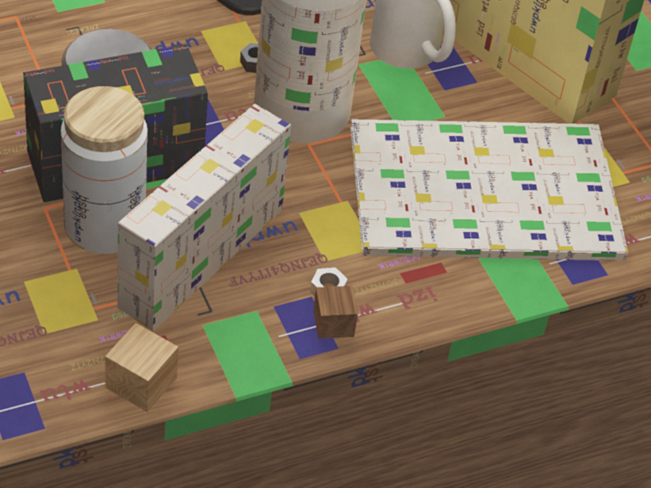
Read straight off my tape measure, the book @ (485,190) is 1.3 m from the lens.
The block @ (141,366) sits 1.1 m from the camera.
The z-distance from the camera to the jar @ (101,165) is 1.2 m.
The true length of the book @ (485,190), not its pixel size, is 0.2 m.
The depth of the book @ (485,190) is 1.3 m.
